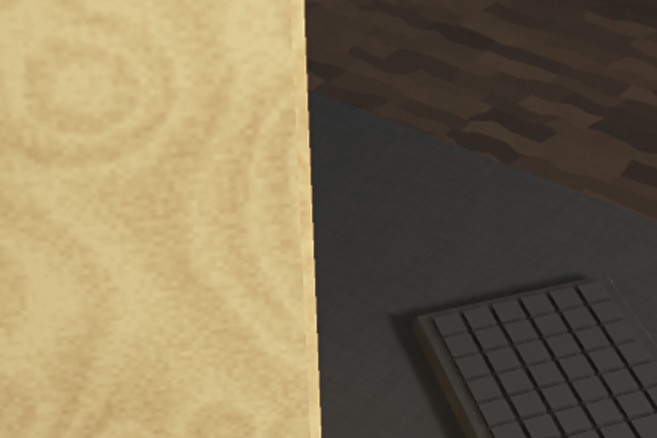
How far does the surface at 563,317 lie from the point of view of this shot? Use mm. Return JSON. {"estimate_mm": 816}
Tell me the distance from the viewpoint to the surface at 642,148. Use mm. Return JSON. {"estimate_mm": 2627}
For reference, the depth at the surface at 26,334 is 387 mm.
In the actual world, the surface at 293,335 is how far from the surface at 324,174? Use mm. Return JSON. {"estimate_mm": 572}
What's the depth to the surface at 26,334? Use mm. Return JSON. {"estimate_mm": 387}
